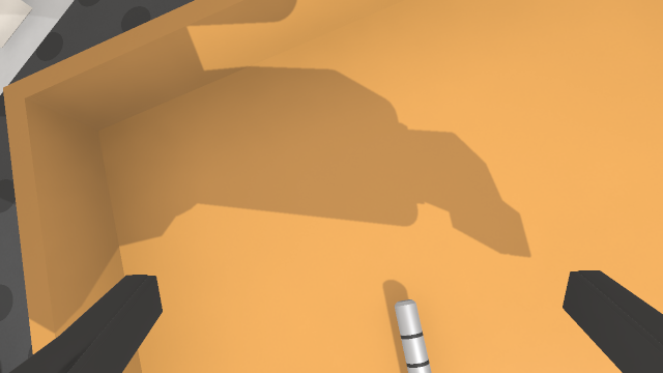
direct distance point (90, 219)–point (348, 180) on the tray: 0.089 metres
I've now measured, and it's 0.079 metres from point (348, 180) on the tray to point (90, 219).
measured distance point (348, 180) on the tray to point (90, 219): 0.079 metres
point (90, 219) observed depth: 0.115 metres
